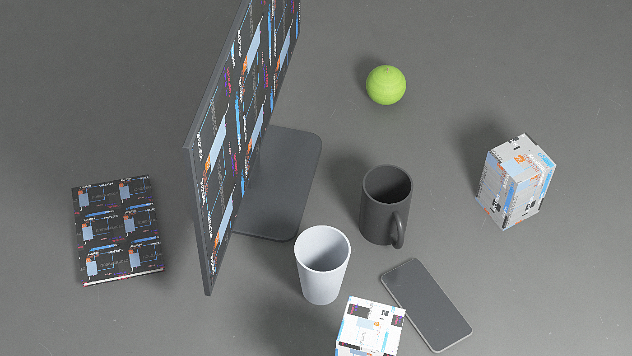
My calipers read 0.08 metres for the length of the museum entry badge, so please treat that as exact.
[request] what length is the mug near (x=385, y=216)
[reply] 0.13 metres
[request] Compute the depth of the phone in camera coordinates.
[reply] 1.35 metres
